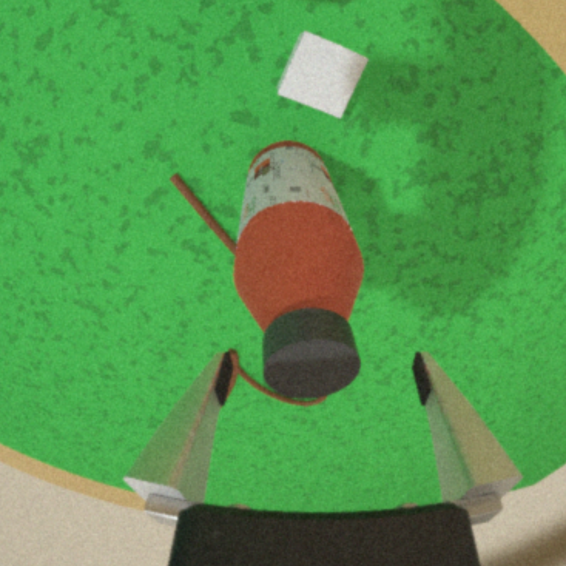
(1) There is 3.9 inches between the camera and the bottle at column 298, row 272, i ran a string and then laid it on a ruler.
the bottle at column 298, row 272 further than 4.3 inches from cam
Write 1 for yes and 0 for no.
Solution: 0
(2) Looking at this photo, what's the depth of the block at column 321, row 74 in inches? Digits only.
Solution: 5.2
